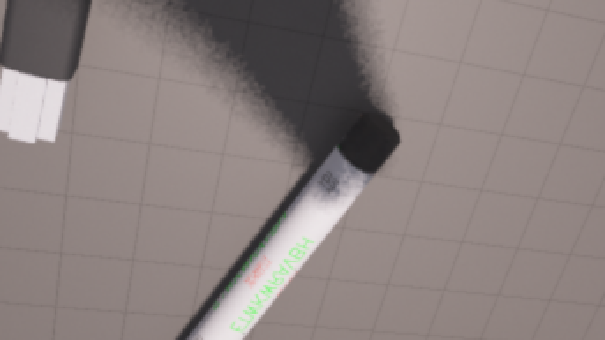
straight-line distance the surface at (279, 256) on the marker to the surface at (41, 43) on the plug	2.8 inches
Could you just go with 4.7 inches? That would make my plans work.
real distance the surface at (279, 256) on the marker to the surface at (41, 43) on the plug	2.8 inches
